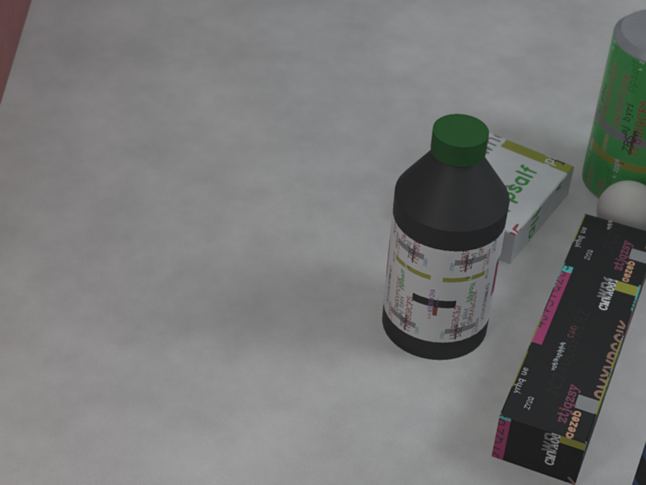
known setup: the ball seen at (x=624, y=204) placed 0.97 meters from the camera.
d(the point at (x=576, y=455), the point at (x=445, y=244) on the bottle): 0.158 meters
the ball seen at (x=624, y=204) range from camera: 0.97 meters
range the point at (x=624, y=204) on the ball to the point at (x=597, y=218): 0.031 meters
